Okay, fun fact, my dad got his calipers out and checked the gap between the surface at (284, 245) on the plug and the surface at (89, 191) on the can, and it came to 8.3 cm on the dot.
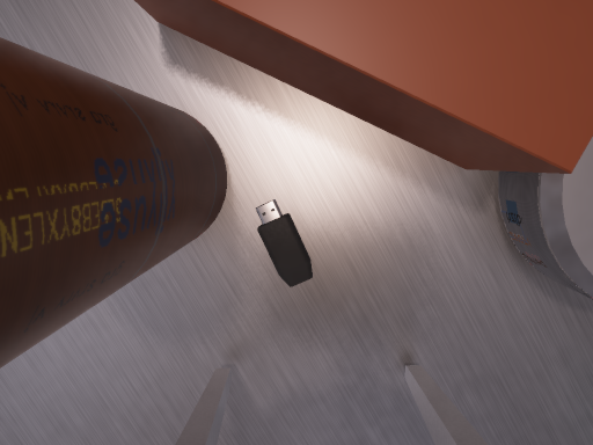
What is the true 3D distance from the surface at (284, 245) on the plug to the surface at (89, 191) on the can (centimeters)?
8.3 cm
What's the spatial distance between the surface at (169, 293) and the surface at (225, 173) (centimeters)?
about 4.7 cm
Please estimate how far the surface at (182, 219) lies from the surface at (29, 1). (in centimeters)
about 9.9 cm
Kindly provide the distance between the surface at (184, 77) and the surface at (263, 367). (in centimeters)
about 10.1 cm
